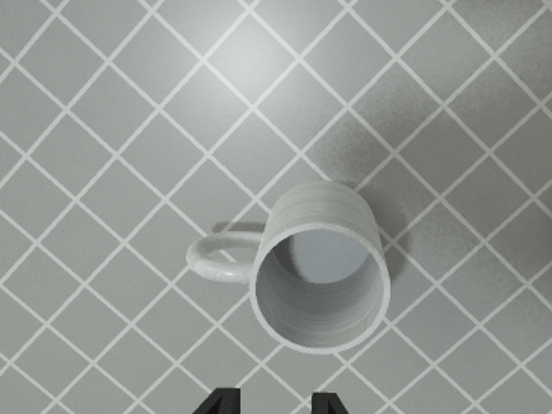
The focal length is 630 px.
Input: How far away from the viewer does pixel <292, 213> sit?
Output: 310 millimetres
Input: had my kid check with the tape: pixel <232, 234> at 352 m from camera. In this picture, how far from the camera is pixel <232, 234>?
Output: It looks closer to 352 millimetres, so I'd double-check that 352 m.
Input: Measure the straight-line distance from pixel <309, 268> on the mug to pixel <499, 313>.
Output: 119 millimetres
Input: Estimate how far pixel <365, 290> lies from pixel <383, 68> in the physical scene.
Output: 122 millimetres
